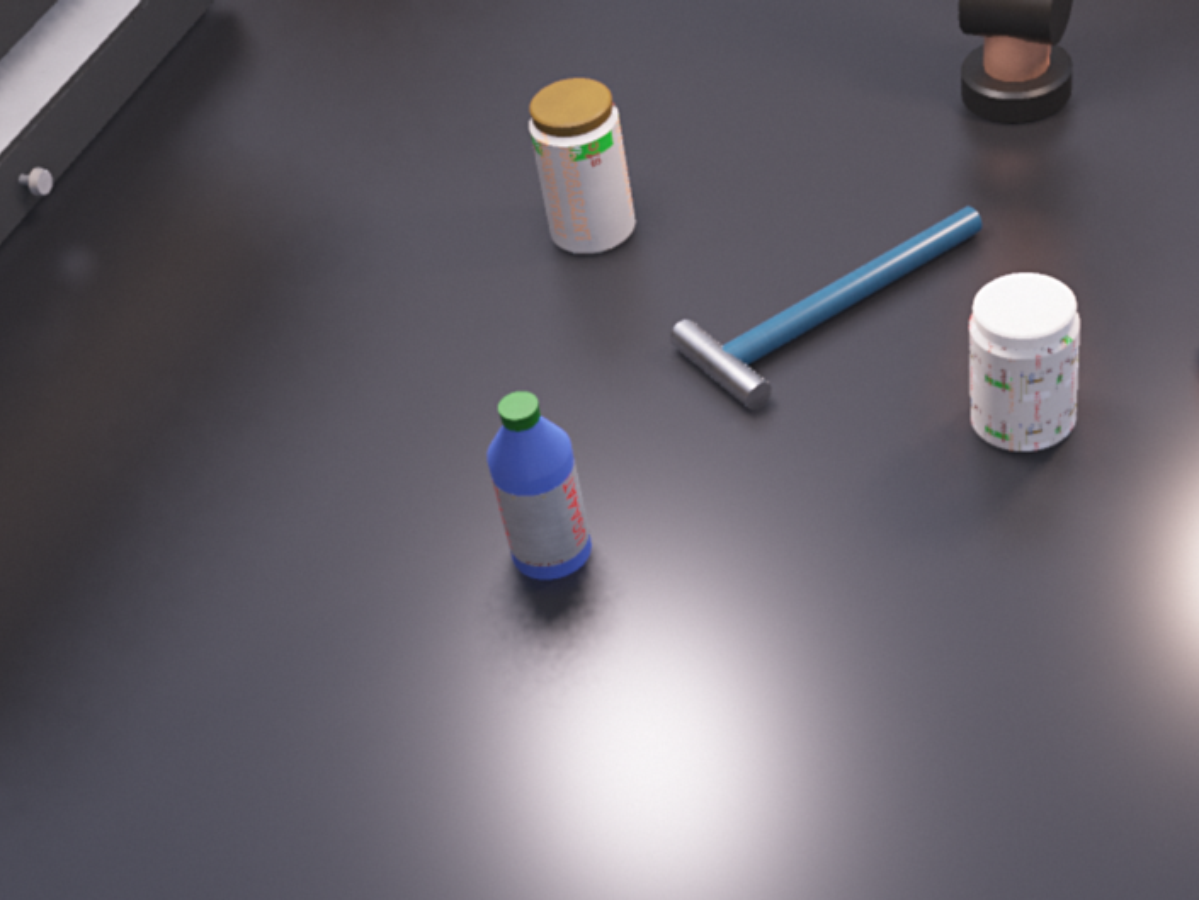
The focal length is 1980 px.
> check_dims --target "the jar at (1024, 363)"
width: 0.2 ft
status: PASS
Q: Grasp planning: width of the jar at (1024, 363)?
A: 0.2 ft wide.
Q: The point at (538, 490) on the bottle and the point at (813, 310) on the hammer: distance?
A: 0.9 ft
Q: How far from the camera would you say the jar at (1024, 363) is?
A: 3.7 ft from the camera.
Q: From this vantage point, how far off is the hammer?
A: 4.2 ft from the camera.
